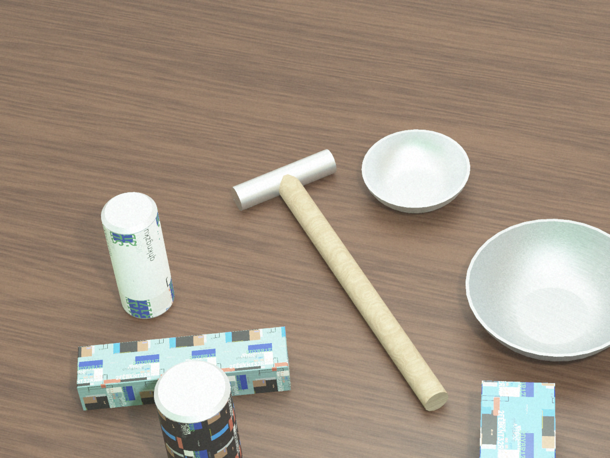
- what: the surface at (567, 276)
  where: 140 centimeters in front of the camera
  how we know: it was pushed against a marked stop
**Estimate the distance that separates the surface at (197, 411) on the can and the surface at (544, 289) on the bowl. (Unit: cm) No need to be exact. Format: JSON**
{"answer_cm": 36}

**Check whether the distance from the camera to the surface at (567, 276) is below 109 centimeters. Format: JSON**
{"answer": false}

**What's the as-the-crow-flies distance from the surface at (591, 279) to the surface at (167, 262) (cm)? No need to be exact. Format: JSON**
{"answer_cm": 37}

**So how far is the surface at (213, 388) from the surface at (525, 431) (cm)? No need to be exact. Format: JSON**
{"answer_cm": 24}

